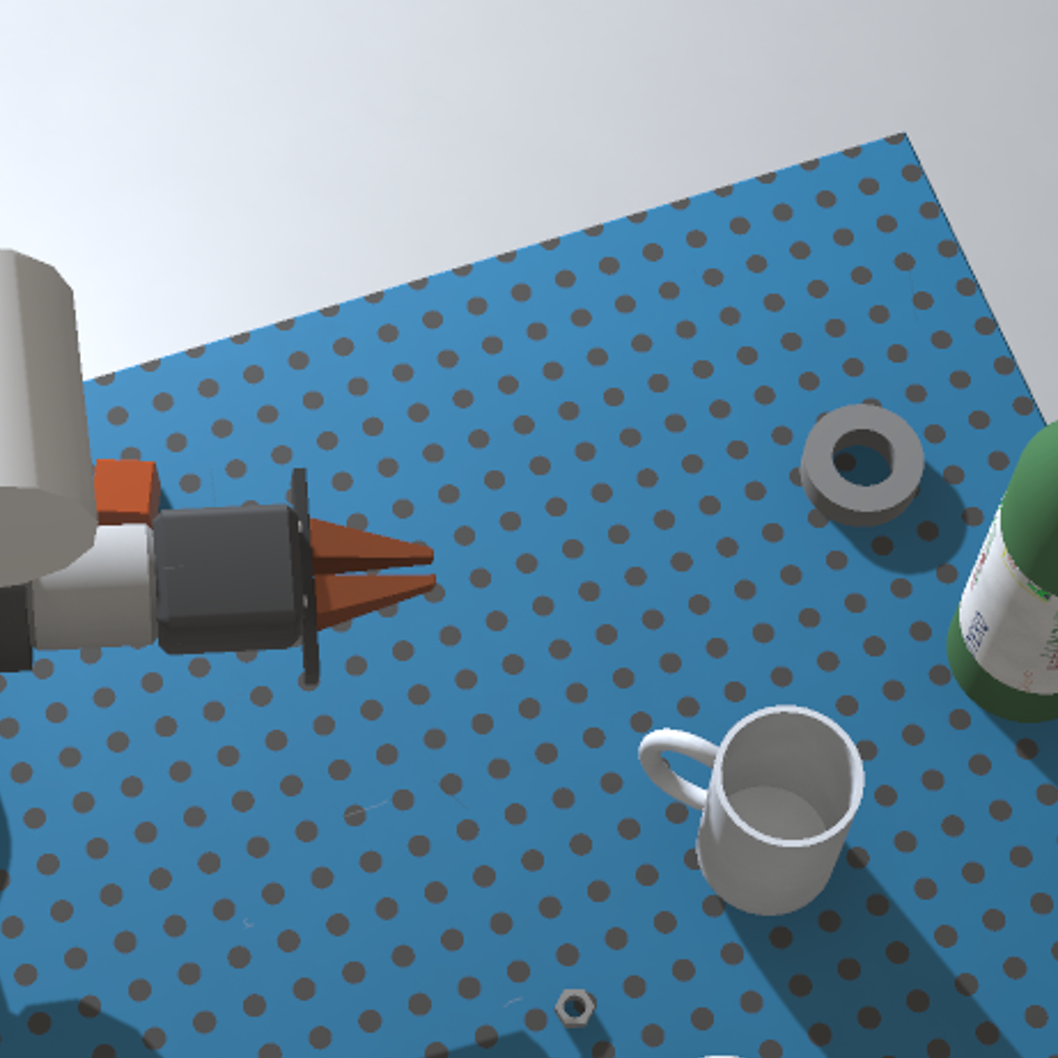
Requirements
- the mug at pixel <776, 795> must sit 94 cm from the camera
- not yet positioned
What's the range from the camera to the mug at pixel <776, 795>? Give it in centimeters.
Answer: Close to 131 cm.
